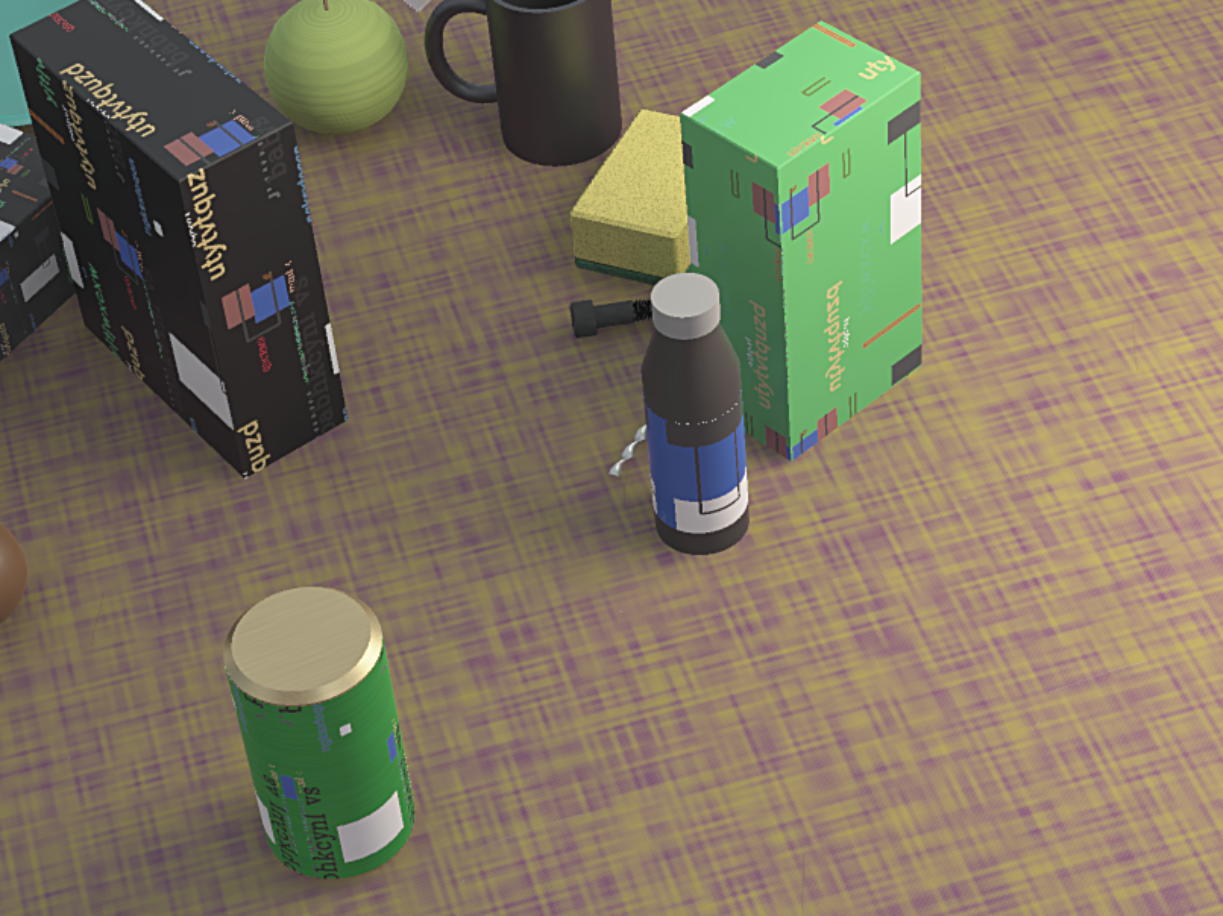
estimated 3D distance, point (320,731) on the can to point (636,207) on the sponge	0.42 m
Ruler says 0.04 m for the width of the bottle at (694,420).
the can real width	0.06 m
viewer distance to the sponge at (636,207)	1.43 m
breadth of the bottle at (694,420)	0.04 m
